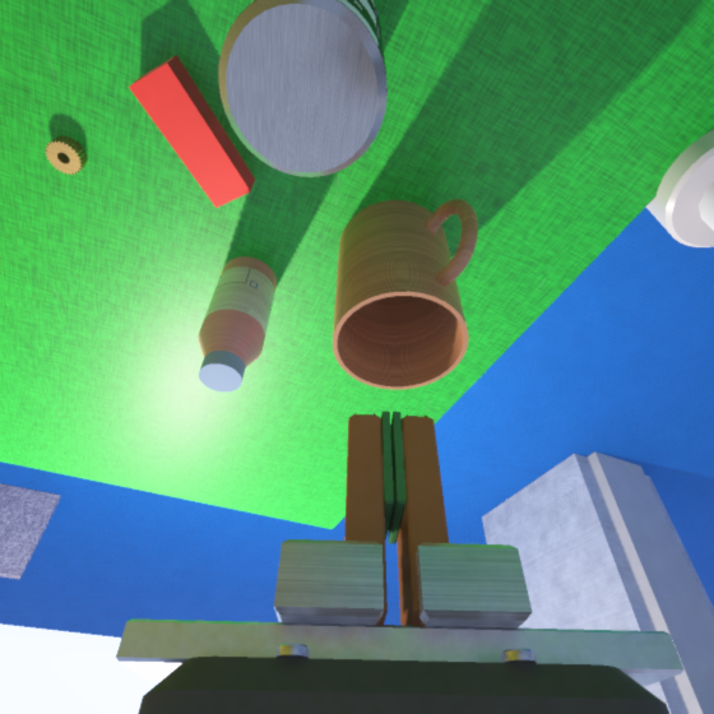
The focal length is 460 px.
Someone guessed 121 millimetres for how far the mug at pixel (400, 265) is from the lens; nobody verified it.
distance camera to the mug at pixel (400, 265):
289 millimetres.
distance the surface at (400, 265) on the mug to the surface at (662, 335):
1282 millimetres.
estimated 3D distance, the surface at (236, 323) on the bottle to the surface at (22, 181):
195 millimetres.
